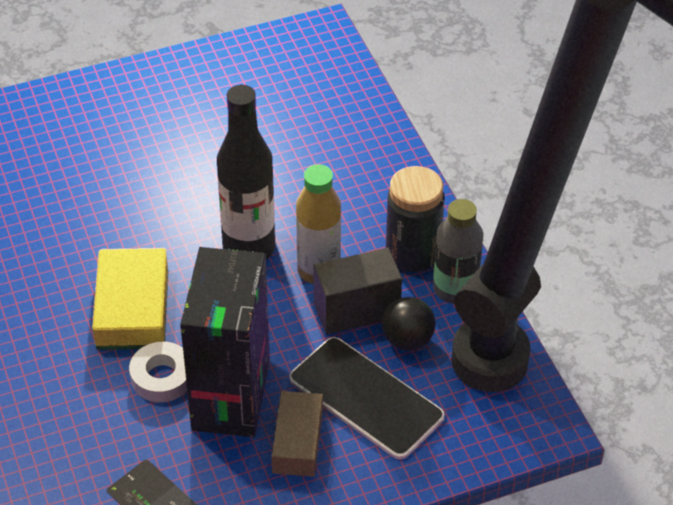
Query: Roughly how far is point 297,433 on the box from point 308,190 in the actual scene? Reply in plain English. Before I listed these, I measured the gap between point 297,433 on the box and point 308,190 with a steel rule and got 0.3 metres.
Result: I get 0.3 metres.
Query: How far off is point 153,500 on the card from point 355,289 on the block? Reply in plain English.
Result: Straight line: 0.35 metres.
